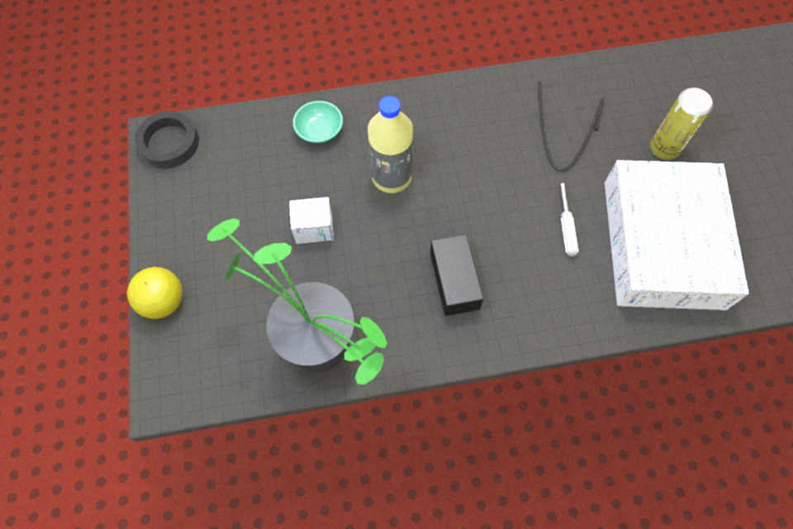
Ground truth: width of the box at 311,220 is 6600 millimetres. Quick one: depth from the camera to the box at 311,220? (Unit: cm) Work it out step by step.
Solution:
6600 millimetres can't be right, so I'll go by the picture.
True span ≈ 6.4 cm
Edges: (291, 222), (331, 218)
Apparent span = √((331 − 291)² + (222 − 218)²) = 40 px
Focal length ≈ 630 px
Distance = focal length × true span / apparent span = 630 × 6.4 / 40 = 100.8 cm
